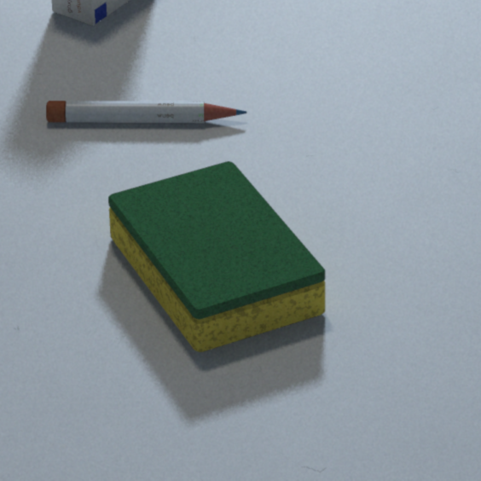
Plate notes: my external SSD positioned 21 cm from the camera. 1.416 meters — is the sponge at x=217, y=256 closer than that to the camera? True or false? True
